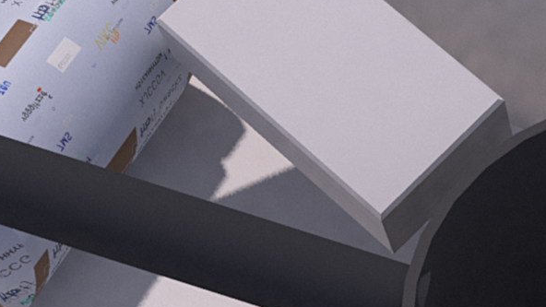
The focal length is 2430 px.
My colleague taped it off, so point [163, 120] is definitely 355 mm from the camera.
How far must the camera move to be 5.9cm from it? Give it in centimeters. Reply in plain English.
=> Going by the figure you gave, it's 29.6cm.
